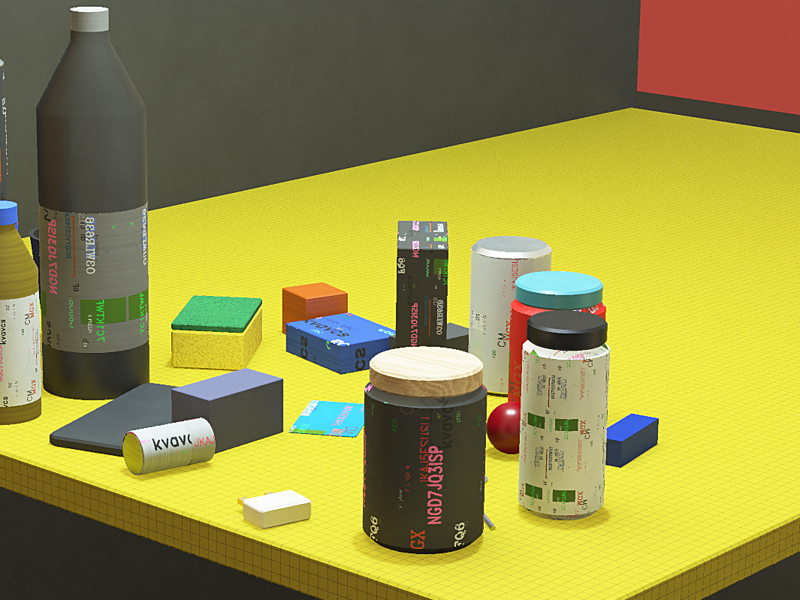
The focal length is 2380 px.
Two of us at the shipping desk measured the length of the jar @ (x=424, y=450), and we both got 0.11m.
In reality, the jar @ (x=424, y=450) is 0.06m wide.
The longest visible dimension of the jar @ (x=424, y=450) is 0.11m.
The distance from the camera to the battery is 1.36m.
